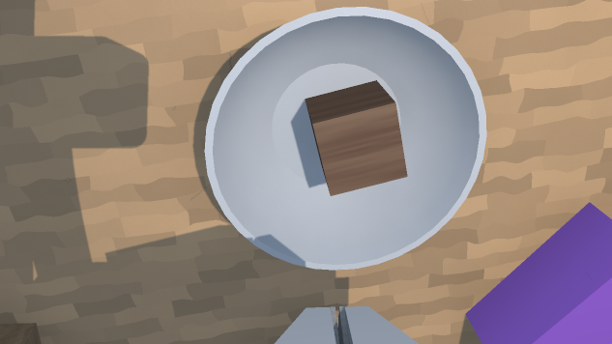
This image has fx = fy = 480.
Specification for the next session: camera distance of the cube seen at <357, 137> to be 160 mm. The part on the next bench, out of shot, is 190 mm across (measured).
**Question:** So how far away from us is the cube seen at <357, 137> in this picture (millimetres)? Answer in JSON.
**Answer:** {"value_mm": 186}

